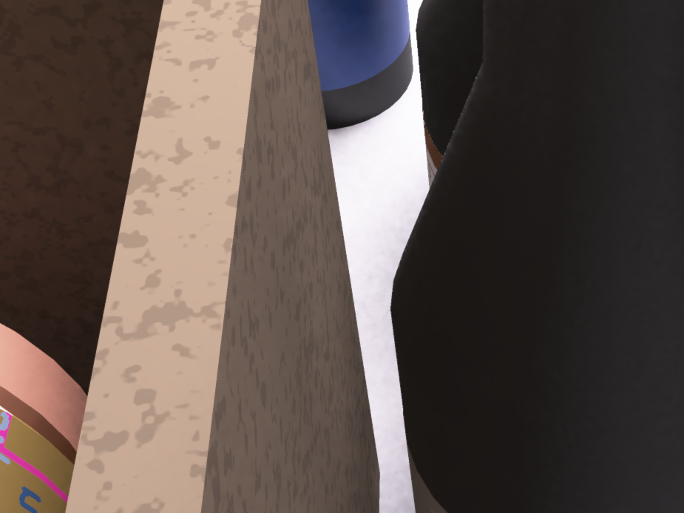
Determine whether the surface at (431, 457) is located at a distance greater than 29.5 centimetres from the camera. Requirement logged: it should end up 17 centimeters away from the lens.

no

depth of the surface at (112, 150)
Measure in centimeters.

25.9

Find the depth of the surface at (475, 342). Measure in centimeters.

17.9

